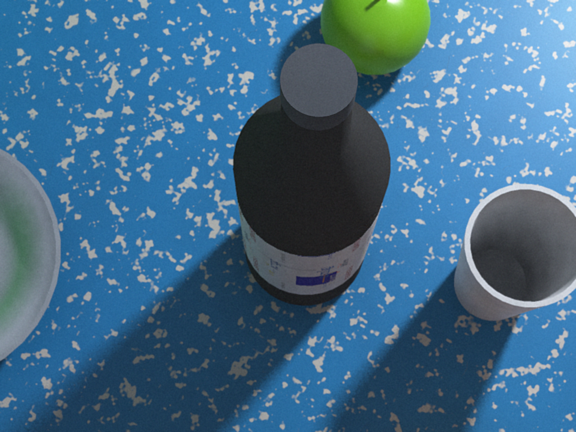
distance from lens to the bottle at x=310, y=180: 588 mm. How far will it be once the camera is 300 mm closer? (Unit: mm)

That comes to 288 mm.

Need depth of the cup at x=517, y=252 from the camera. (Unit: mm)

The depth is 824 mm.

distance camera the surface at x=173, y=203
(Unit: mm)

849 mm from the camera.

